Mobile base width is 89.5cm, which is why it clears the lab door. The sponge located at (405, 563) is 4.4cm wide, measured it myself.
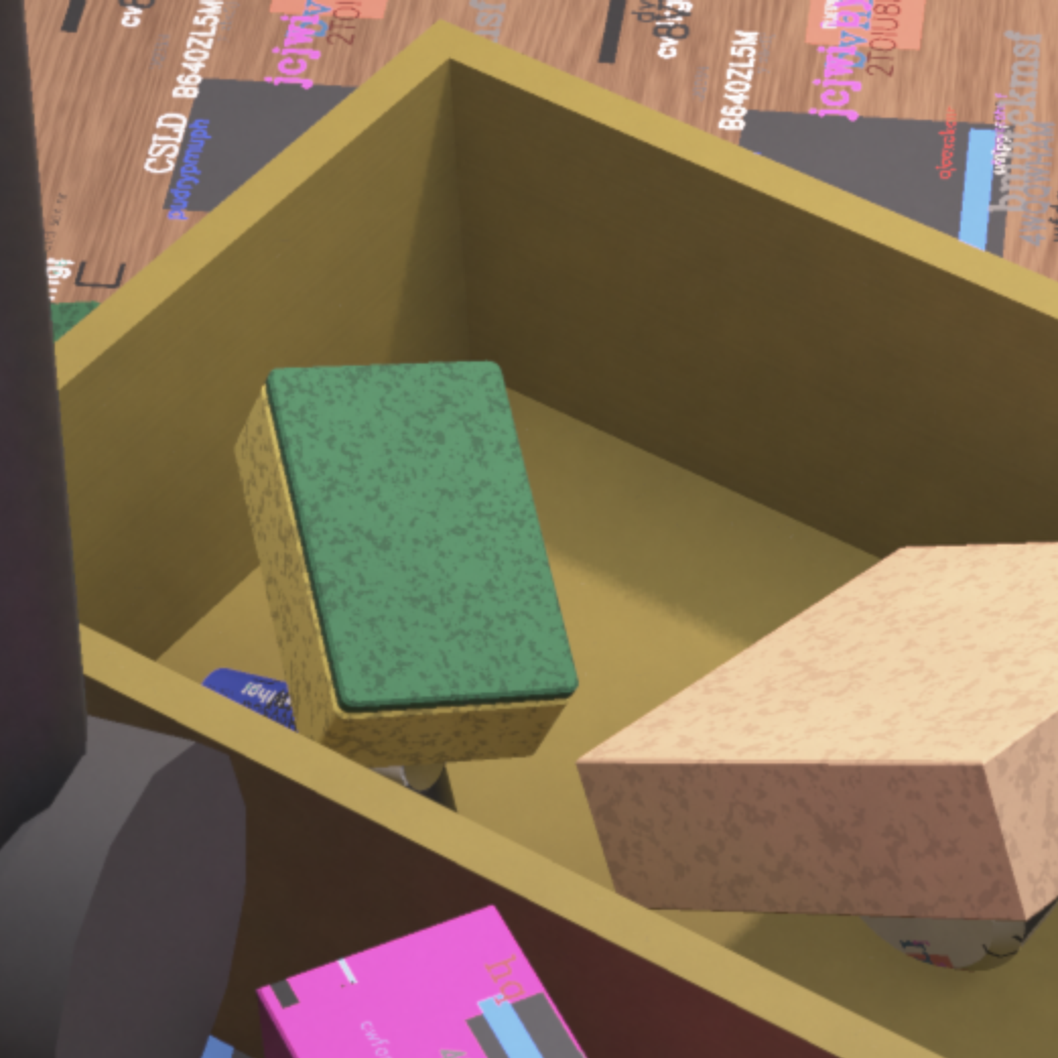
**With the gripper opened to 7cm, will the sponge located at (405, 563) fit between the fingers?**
yes

